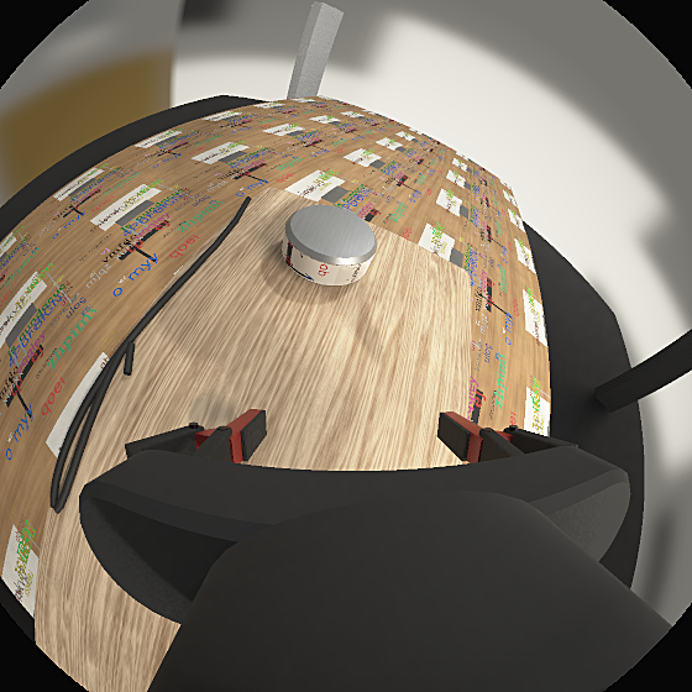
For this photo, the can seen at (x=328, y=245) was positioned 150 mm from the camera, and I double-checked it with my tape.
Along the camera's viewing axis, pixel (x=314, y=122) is 340 mm out.
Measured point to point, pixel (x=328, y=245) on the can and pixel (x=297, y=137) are 270 mm apart.
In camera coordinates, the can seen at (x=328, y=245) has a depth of 150 mm.
